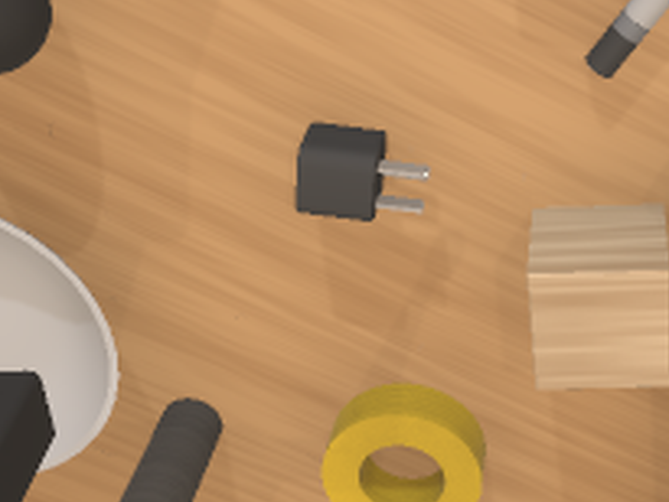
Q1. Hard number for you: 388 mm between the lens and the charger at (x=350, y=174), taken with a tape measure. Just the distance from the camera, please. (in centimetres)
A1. Measured from the camera, the charger at (x=350, y=174) is 38.8 cm away.

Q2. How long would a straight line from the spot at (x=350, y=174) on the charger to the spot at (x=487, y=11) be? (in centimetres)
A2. The direct distance between the spot at (x=350, y=174) on the charger and the spot at (x=487, y=11) works out to 6.6 cm.

